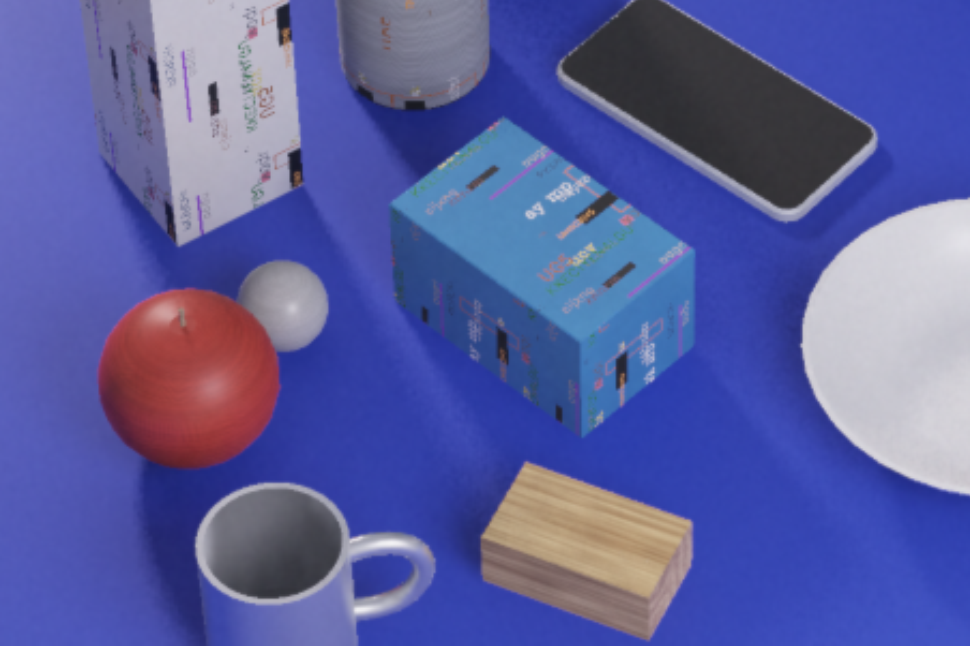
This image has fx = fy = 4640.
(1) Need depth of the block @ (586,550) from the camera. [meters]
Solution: ~2.05 m.
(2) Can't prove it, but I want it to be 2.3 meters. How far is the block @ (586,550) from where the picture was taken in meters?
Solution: ~2.05 m.
